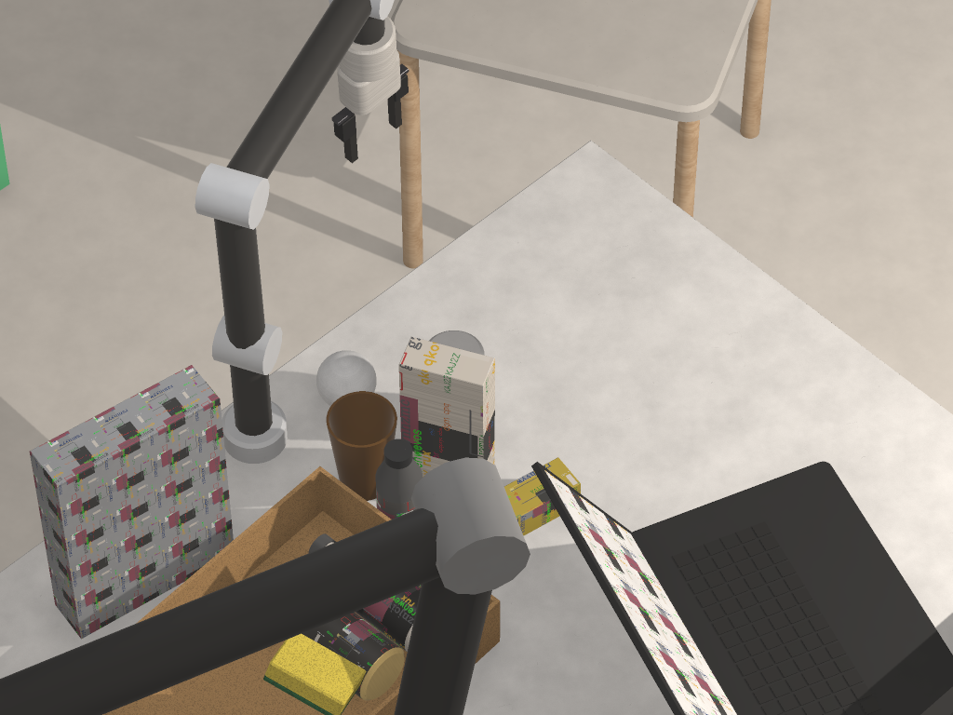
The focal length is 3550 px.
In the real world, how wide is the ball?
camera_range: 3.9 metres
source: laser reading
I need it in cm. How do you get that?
Distance from the camera ~ 390.0 cm, as given
Endpoints: (316, 383), (373, 366)
Span in the image = sqrt((373 - 316)**2 + (383 - 366)**2) = 59 px
Physical span = distance from the camera * span in the image / focal length = 390.0 * 59 / 3550 = 6.5 cm
